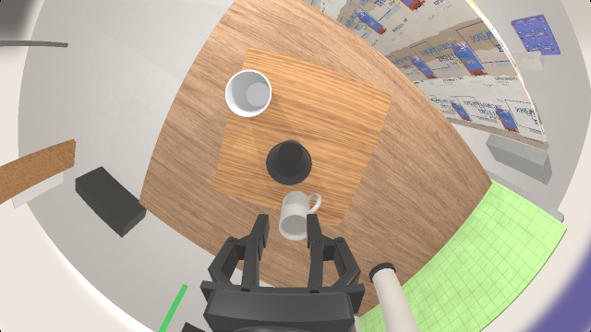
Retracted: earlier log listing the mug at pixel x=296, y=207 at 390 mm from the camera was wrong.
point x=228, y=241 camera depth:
135 mm.
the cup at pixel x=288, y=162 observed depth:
479 mm.
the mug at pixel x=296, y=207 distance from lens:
427 mm.
